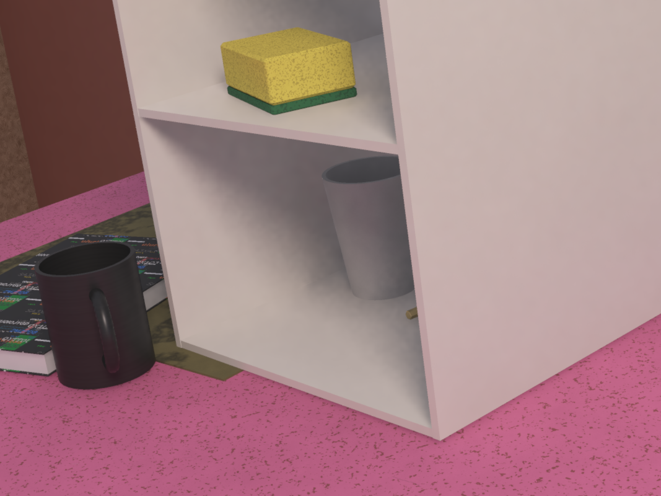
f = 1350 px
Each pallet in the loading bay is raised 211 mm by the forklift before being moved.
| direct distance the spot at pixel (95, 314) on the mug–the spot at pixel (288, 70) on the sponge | 207 mm. |
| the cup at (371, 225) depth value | 982 mm. |
